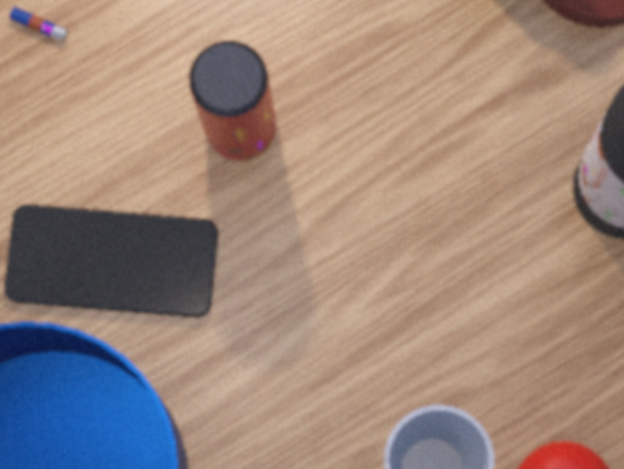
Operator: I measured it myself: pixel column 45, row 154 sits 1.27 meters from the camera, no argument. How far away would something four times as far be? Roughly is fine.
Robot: 5.08 meters
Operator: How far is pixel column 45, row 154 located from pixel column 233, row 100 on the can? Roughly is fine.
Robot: 0.19 meters
